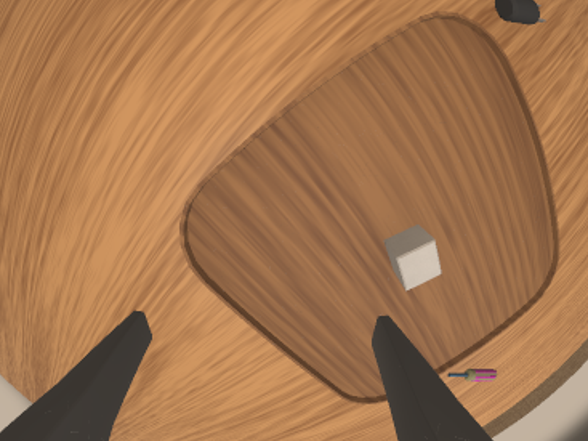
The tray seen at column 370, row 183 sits 16.2 cm from the camera.
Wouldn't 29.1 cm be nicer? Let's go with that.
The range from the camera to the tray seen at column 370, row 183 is 16.2 cm.
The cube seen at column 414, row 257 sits 14.9 cm from the camera.
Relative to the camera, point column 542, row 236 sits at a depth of 17.6 cm.
